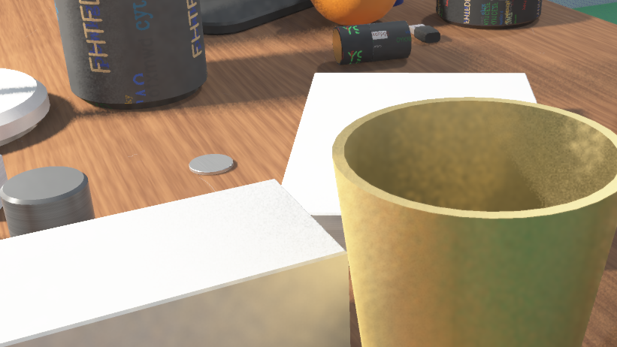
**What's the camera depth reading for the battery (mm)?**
561 mm

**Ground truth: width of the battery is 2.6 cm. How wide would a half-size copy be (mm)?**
13 mm

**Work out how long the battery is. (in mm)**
54 mm

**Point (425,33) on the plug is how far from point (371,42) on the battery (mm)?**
68 mm

